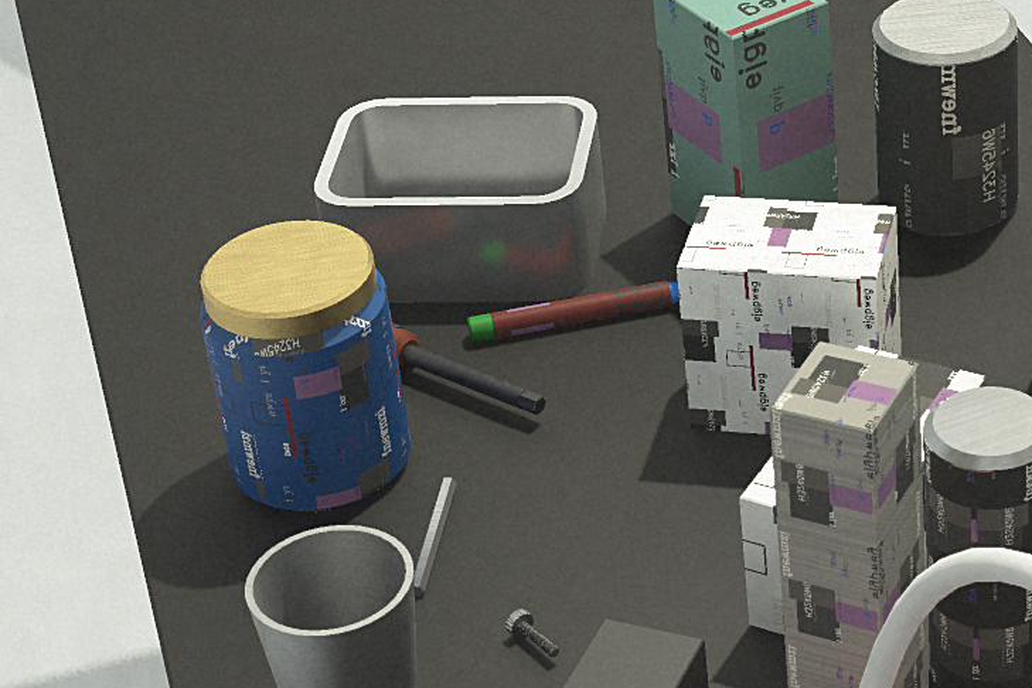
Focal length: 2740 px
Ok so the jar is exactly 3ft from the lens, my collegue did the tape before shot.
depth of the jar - 3ft
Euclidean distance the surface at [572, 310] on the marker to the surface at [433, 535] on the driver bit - 0.4ft
